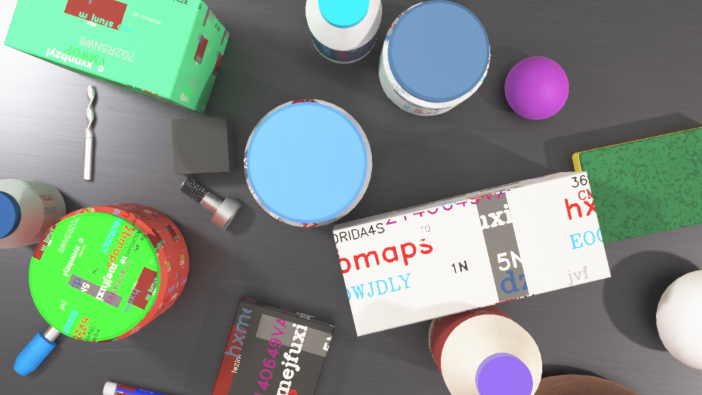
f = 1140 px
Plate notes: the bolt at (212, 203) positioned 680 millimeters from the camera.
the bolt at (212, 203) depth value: 680 millimeters.
